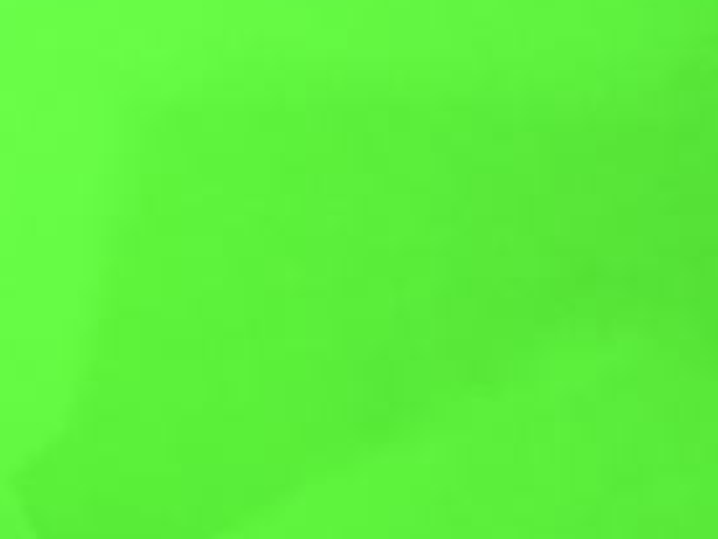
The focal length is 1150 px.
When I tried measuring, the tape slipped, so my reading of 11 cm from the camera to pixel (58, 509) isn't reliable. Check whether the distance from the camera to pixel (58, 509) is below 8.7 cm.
no
